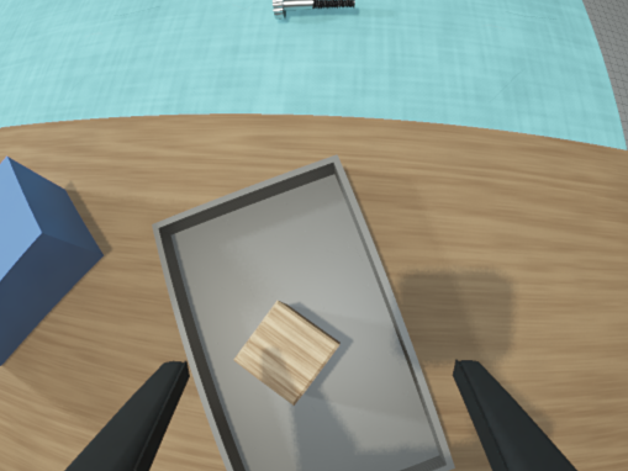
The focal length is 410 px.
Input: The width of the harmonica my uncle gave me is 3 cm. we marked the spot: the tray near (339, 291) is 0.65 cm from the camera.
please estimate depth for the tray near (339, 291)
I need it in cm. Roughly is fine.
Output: Roughly 19 cm. The 0.65 cm figure must have the wrong number or unit.
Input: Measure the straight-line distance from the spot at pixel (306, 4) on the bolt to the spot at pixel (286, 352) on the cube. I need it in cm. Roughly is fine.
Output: 20 cm
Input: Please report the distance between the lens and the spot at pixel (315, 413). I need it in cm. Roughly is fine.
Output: 18 cm
